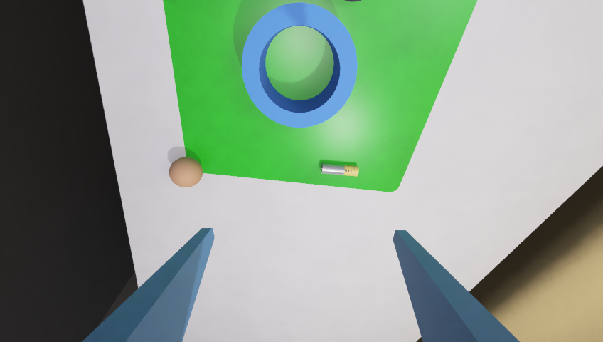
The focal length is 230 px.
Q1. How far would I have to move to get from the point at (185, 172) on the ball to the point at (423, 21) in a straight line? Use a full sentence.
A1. From the point at (185, 172) on the ball to the point at (423, 21) it is 12.3 in.

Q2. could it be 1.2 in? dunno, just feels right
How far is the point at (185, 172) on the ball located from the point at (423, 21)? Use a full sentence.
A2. The distance from the point at (185, 172) on the ball to the point at (423, 21) is 12.3 in.

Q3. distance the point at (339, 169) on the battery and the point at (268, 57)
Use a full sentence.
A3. A straight line from the point at (339, 169) on the battery to the point at (268, 57) would be 6.4 in long.

